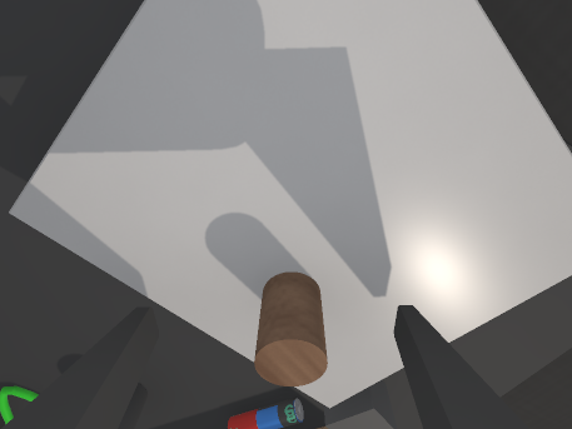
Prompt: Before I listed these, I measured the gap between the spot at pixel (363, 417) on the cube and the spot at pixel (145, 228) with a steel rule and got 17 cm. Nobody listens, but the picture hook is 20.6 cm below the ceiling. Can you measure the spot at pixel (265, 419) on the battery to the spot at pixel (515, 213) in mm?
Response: Straight line: 215 millimeters.

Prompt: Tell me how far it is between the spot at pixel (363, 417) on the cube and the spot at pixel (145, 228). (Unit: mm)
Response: It comes to 170 millimeters.

